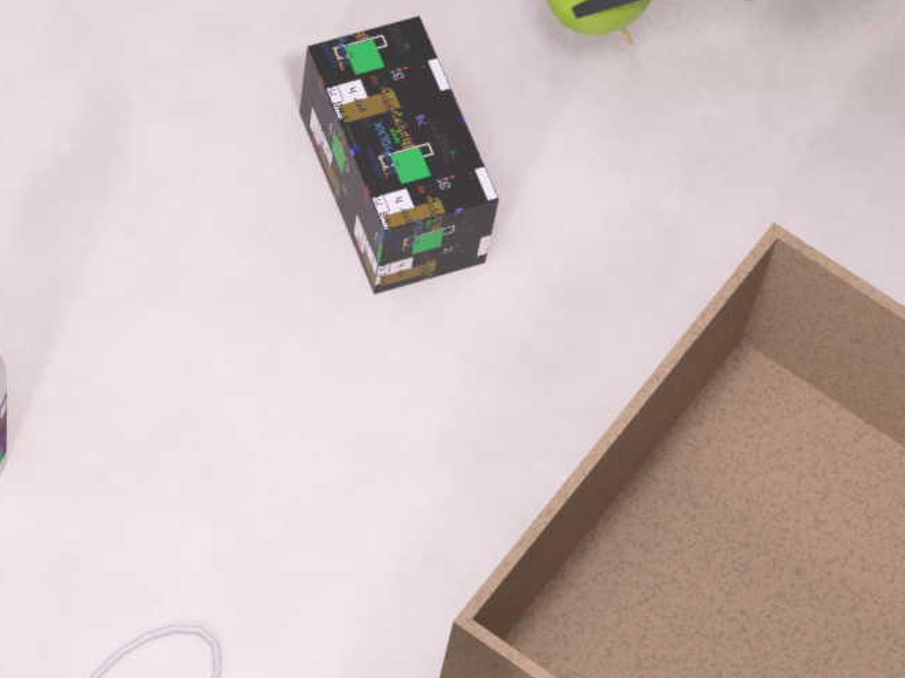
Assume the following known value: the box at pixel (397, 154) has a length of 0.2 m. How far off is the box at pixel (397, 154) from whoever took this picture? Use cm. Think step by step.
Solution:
True size ≈ 20.0 cm (given)
Edges: (349, 35), (447, 273)
Apparent size = √((447 - 349)² + (273 - 35)²) = 257 px
Focal length ≈ 3800 px
Distance = focal length × true size / apparent size = 3800 × 20.0 / 257 = 295.7 cm
